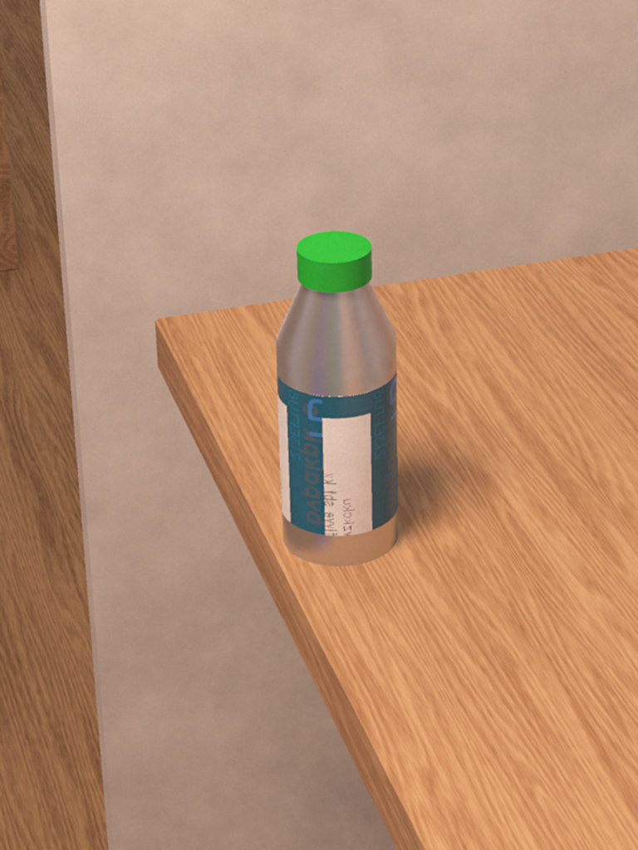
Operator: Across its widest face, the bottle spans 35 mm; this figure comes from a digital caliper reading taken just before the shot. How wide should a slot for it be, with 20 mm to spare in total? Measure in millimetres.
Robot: 55 mm.
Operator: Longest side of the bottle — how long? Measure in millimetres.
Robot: 102 mm.
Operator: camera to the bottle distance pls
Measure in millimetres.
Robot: 730 mm.
